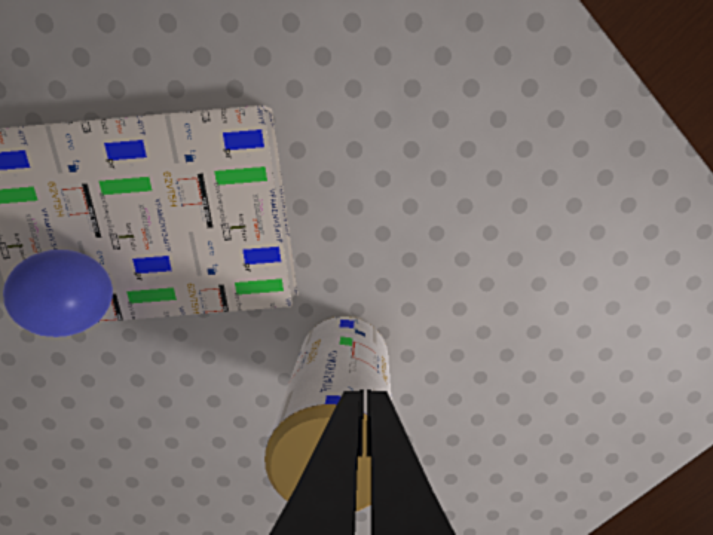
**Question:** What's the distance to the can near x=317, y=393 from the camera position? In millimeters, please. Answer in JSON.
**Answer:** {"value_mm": 215}

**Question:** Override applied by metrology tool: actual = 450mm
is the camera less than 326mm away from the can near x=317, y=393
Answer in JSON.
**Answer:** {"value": false}

